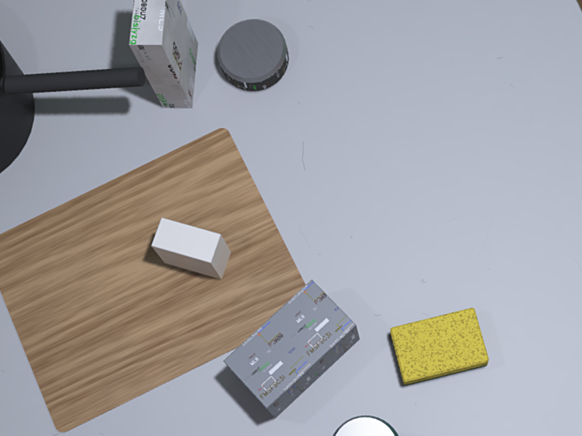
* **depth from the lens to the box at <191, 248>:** 4.2 ft
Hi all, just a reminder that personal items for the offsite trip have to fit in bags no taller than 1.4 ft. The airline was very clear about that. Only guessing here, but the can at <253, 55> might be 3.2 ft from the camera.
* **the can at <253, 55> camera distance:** 4.6 ft
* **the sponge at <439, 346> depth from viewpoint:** 4.2 ft
